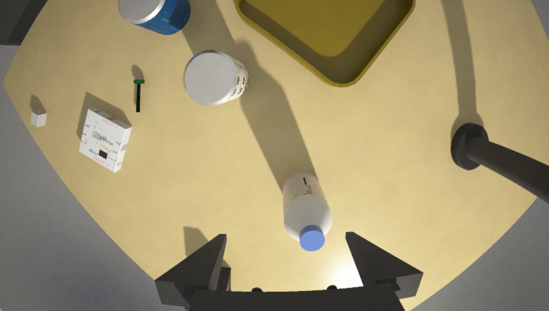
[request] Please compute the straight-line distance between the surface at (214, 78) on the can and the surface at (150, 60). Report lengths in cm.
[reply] approximately 19.1 cm
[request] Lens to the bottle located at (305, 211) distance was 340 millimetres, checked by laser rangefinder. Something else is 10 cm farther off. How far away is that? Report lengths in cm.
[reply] 44 cm
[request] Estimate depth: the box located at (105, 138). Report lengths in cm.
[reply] approximately 42.4 cm
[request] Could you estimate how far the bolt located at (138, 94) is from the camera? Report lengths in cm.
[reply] approximately 41.4 cm
